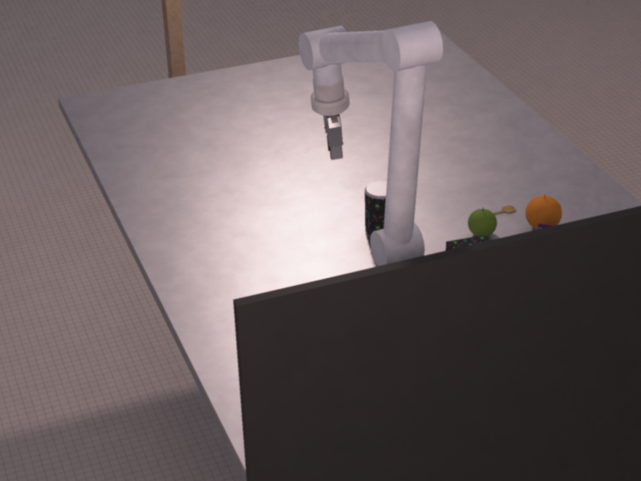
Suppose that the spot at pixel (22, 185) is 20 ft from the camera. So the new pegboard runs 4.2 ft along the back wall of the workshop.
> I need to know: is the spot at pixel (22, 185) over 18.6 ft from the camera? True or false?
true
